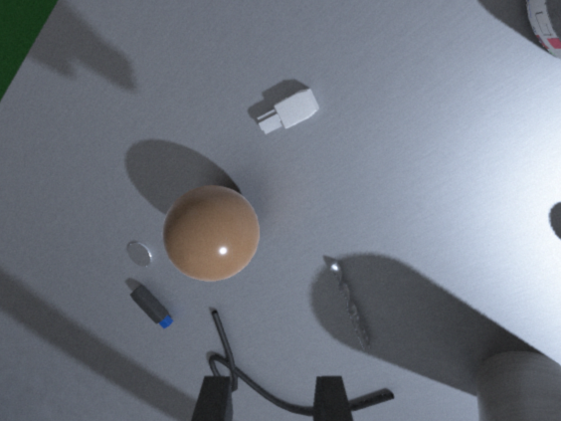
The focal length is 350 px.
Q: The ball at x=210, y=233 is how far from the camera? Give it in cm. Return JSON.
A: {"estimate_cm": 21.3}
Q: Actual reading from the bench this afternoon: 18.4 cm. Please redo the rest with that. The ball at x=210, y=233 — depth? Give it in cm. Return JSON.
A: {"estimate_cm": 18.4}
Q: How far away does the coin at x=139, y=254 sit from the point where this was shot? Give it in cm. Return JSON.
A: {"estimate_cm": 28}
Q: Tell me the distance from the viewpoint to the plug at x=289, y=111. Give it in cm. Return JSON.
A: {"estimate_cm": 18.5}
